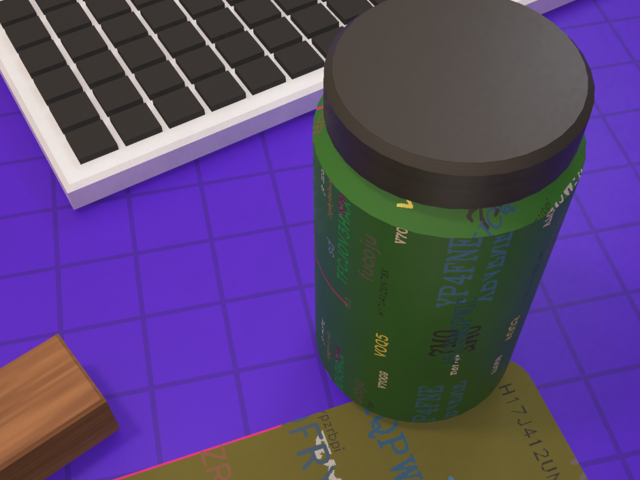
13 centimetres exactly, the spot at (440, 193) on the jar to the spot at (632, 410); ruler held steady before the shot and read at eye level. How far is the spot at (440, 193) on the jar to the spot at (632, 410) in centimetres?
13 centimetres.
